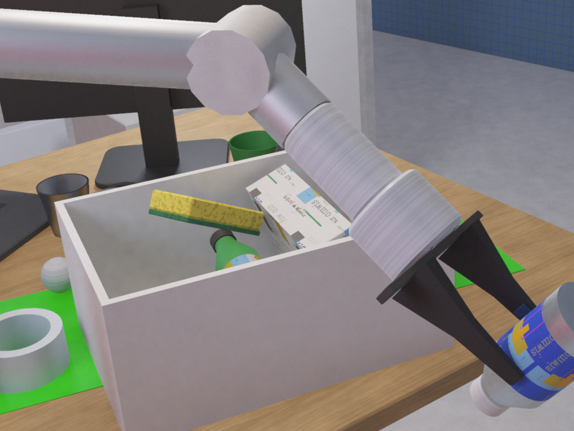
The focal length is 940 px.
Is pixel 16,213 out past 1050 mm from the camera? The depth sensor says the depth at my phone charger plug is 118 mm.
yes

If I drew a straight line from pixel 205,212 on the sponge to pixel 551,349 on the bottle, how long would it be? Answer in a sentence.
The 3D distance between pixel 205,212 on the sponge and pixel 551,349 on the bottle comes to 510 mm.

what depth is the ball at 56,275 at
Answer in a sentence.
The depth of the ball at 56,275 is 1221 mm.

